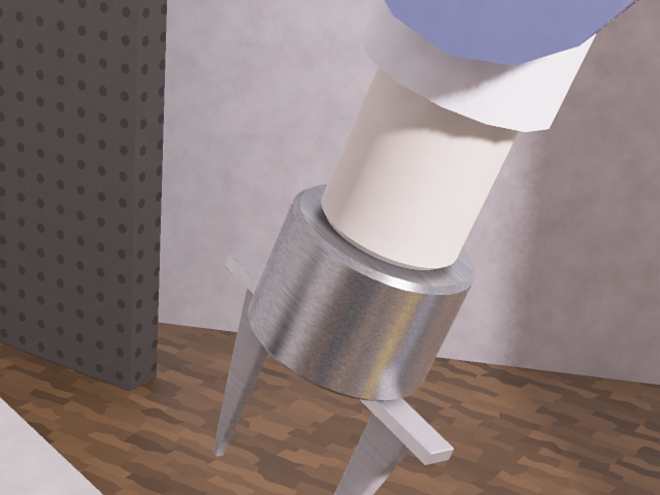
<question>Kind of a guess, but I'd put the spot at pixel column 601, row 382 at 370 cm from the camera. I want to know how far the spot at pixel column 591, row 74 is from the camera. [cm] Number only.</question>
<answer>267.9</answer>
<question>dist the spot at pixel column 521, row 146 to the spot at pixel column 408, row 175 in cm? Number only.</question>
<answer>228.9</answer>
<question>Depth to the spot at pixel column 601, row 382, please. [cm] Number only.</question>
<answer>286.7</answer>
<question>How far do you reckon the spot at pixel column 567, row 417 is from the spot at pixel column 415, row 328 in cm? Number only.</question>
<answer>226.2</answer>
